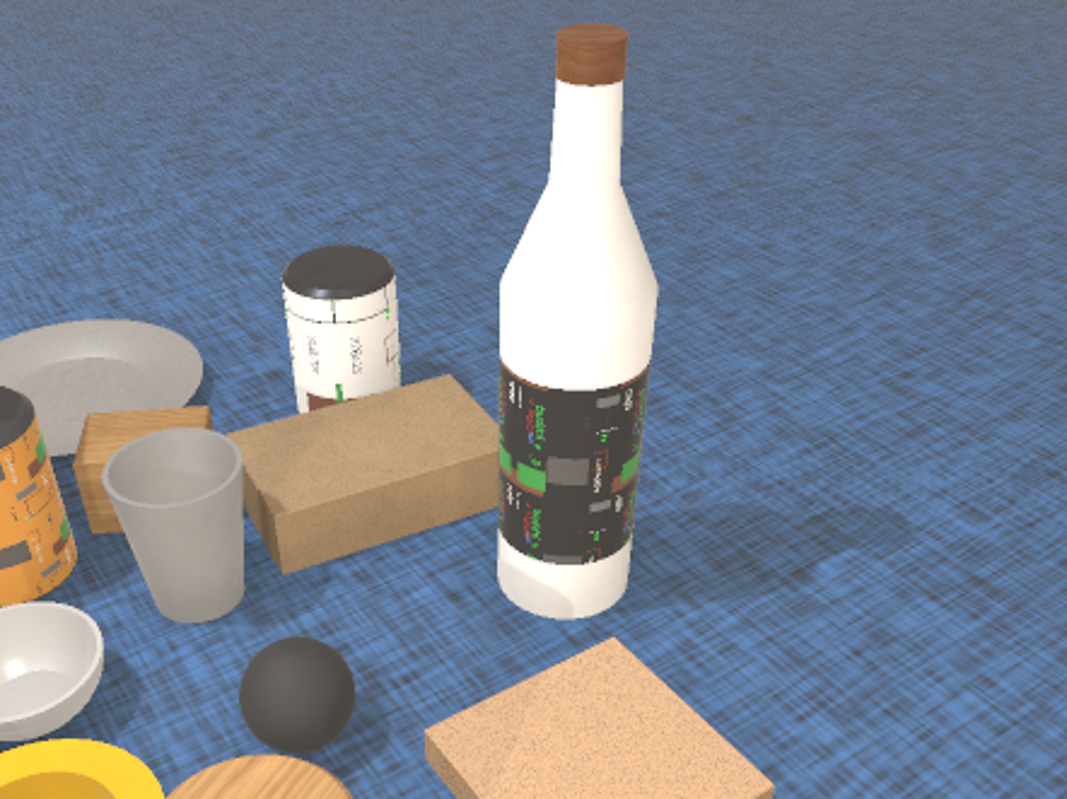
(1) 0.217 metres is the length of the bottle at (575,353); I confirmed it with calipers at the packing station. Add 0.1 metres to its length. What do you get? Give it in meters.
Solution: 0.317 metres
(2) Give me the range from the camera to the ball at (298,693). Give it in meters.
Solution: ~0.376 metres
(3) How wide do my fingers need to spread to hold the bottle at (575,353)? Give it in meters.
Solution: ~0.052 metres
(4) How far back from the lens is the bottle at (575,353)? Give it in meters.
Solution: ~0.377 metres
